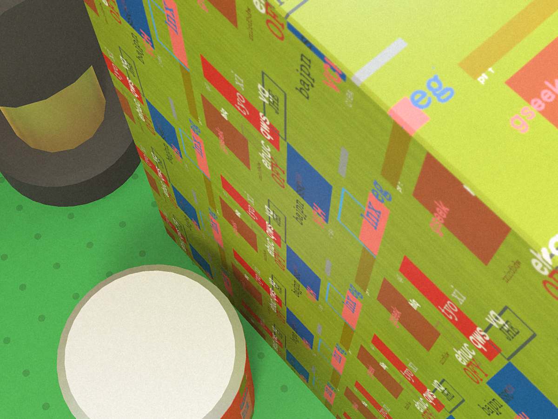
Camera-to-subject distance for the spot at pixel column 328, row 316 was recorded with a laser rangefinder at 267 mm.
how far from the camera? 267 mm.
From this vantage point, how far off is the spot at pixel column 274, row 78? Roughly 169 mm.
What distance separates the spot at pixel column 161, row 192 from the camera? Roughly 358 mm.
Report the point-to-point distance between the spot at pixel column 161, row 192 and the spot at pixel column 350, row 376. Roughly 114 mm.
